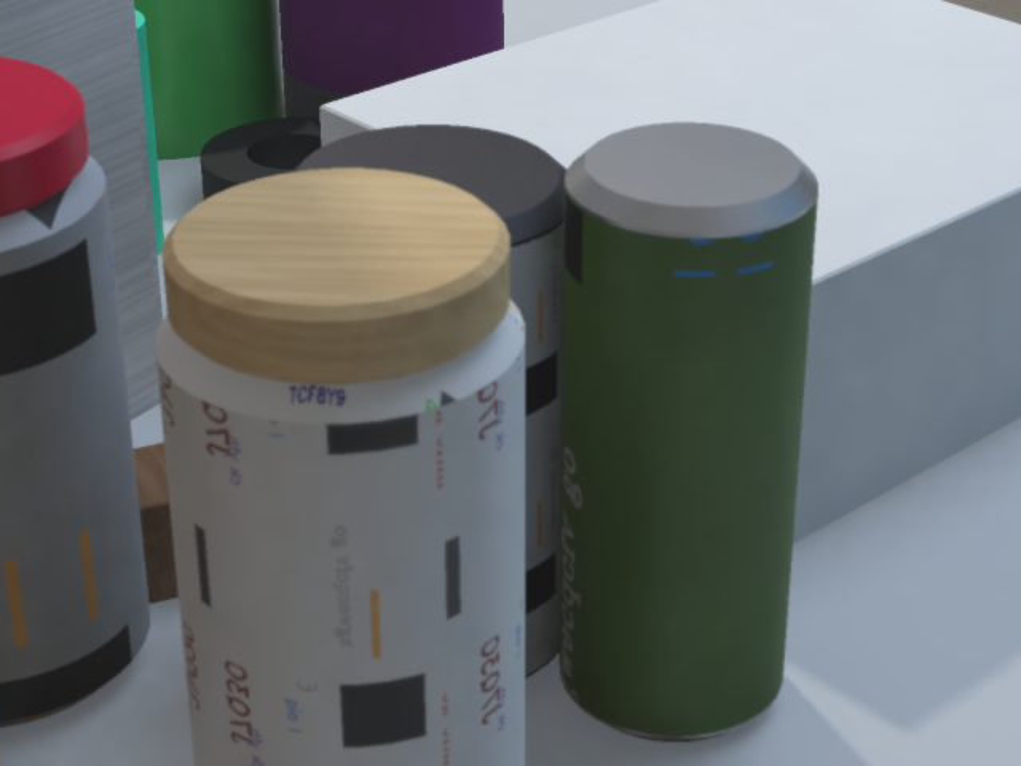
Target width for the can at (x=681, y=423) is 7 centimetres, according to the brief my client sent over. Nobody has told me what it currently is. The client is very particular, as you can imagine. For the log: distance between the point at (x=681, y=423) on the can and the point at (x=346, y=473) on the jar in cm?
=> Around 10 centimetres
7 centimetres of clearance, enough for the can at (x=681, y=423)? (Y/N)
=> Y
